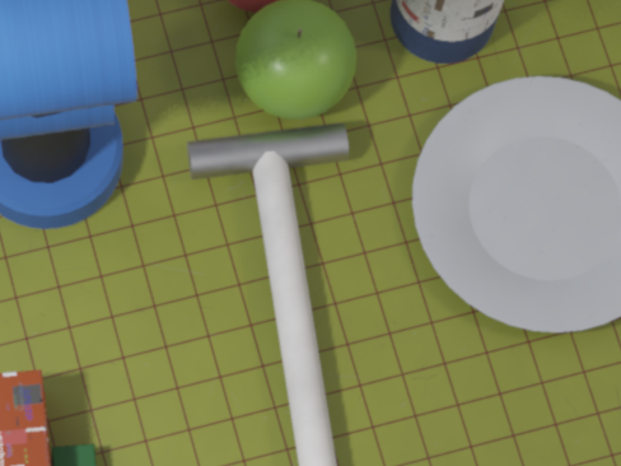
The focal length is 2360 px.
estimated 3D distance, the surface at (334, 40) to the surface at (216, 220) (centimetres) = 15
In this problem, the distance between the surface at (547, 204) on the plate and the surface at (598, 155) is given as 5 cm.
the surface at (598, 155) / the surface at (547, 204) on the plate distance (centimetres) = 5
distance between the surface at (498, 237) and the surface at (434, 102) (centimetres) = 11
